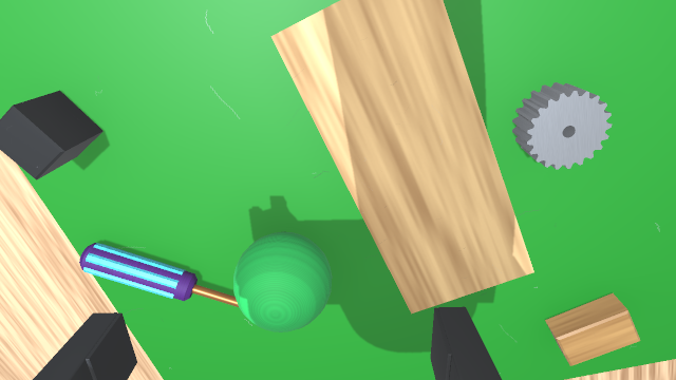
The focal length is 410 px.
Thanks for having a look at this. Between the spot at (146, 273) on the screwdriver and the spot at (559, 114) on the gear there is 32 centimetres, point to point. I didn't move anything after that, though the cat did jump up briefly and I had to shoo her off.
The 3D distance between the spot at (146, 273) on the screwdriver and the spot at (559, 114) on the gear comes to 32 centimetres.
